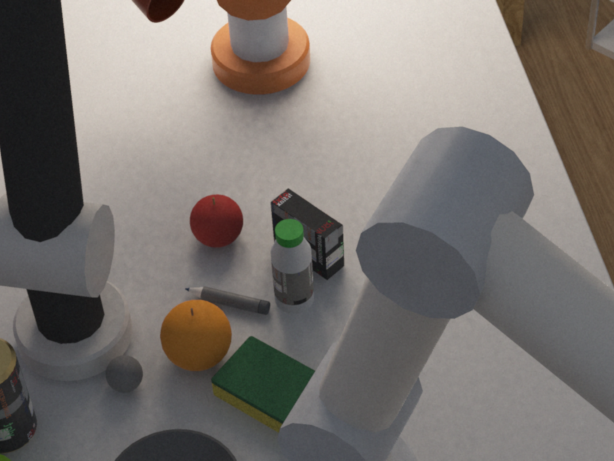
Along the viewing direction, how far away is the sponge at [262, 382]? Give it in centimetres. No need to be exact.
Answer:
151cm
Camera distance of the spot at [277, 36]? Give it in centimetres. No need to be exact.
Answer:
181cm
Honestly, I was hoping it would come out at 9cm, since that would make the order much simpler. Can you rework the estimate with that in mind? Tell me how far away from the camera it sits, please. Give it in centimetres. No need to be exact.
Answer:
181cm
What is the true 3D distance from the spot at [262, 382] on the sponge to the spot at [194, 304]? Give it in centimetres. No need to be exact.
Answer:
11cm
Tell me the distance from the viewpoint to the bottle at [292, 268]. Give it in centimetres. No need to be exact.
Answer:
154cm
